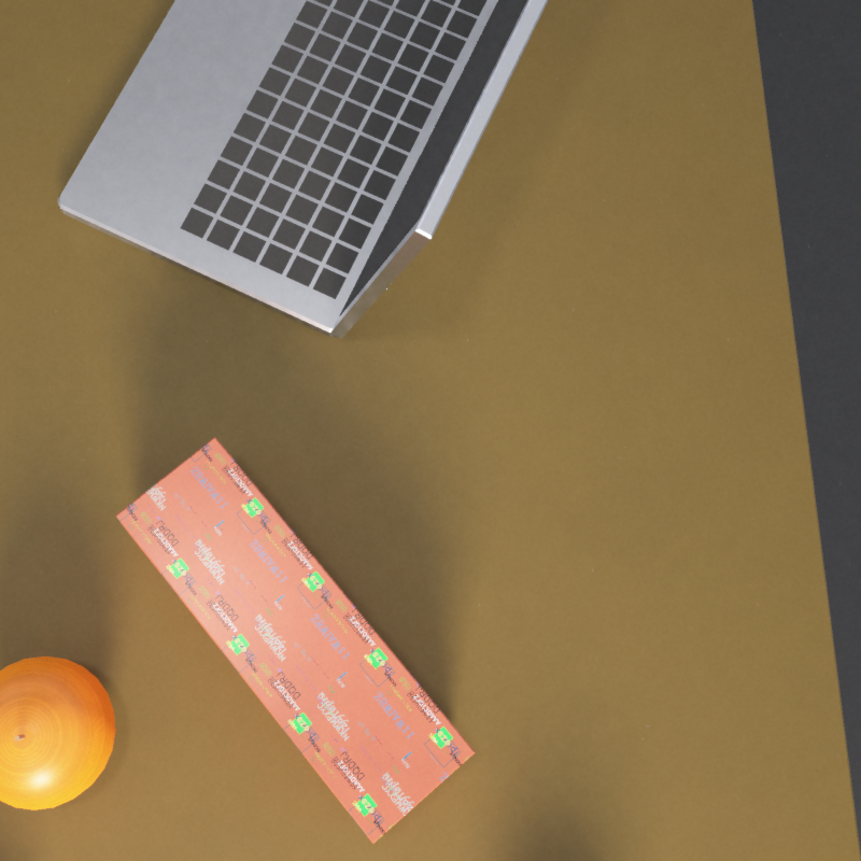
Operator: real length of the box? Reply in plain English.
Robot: Along its longest axis, the box measures 0.213 metres.
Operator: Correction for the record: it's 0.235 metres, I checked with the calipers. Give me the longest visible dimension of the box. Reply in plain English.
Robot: The true length of the box, not its pixel size, is 0.235 metres.
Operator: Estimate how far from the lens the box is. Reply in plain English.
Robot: The camera is separated from the box by 0.557 metres.
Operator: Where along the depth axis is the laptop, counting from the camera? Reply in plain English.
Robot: The laptop has a depth from the camera of 0.702 metres.
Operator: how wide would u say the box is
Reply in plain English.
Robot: The width across the box works out to 0.075 metres.
